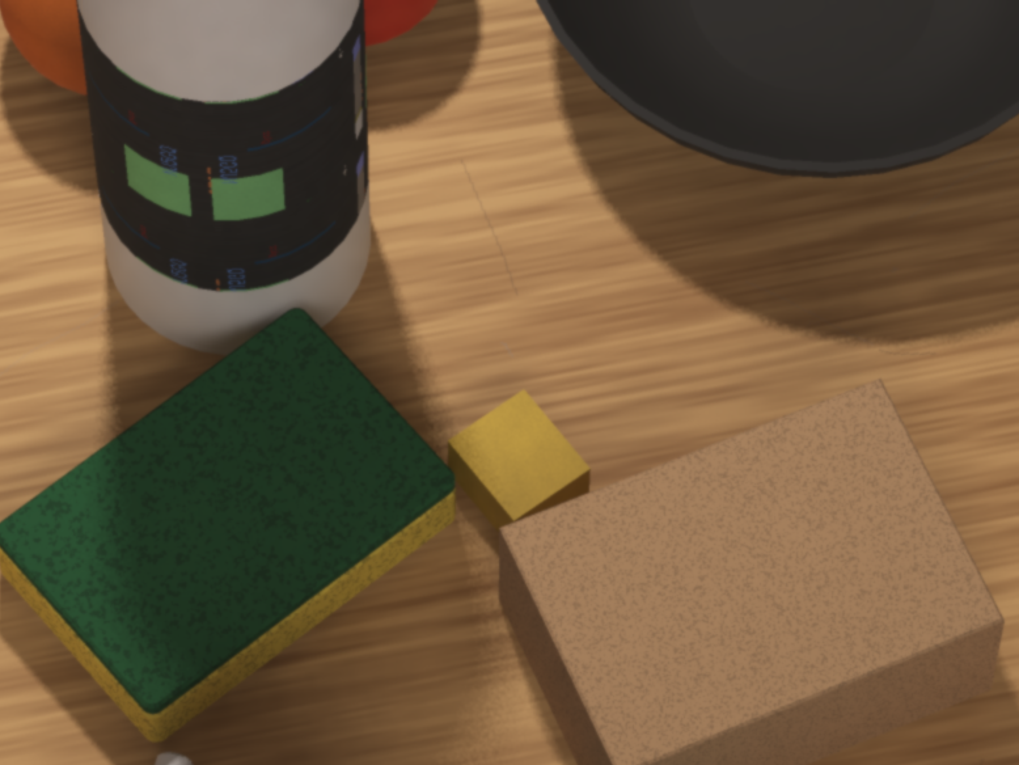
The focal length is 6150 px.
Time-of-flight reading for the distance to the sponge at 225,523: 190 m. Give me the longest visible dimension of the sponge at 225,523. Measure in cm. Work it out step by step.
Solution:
190 m can't be right, so I'll go by the picture.
Distance: about 169.7 cm
Edge pixels: (64, 644), (387, 400)
Apparent size = sqrt((387 - 64)^2 + (644 - 400)^2) = 405 px
Physical size = distance * apparent size / focal length = 169.7 * 405 / 6150 = 11.2 cm
